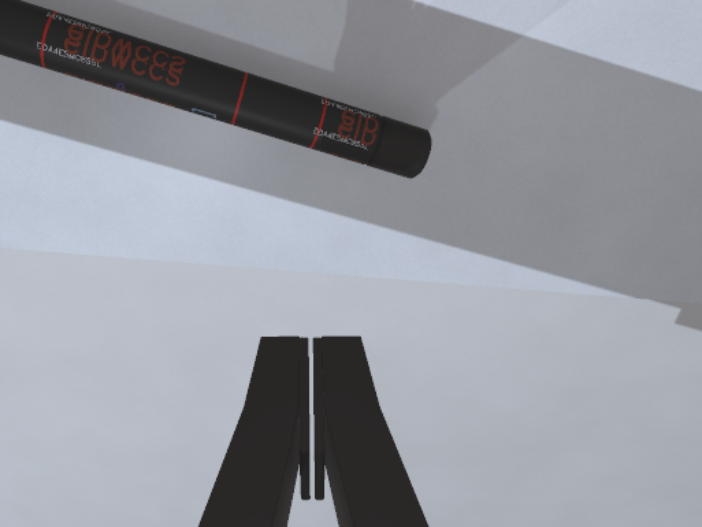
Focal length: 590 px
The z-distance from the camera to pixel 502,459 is 250 millimeters.
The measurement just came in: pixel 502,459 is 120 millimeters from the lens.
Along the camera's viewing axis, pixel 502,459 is 120 millimeters out.
